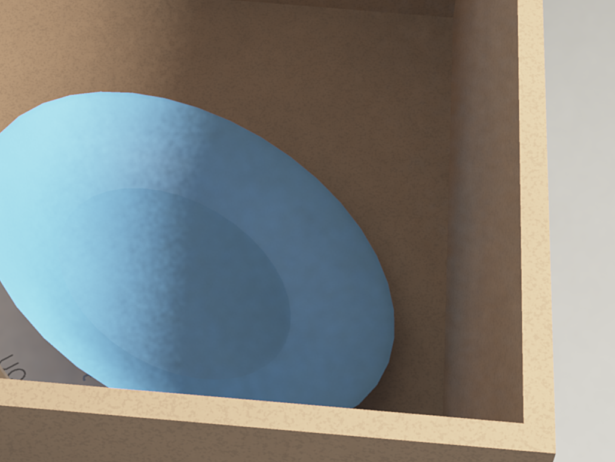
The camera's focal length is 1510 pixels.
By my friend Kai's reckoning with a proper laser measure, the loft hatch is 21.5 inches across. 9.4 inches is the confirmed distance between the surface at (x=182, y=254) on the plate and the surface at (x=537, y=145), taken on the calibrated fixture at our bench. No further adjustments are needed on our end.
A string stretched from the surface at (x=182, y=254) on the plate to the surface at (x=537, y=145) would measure 9.4 inches.
